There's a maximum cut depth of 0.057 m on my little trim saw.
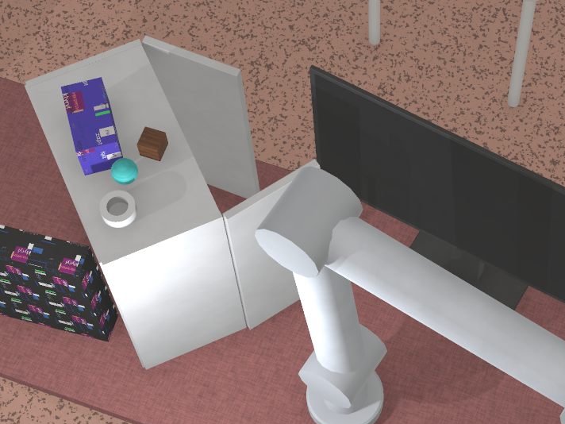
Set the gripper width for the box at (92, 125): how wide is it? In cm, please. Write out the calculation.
Distance ≈ 210.7 cm
Opposite edges: (70, 131), (114, 121)
Size in the image = √((114 - 70)² + (131 - 121)²) = 45 px
Focal length ≈ 1430 px
Physical size = distance × size in the image / focal length = 210.7 × 45 / 1430 = 6.6 cm
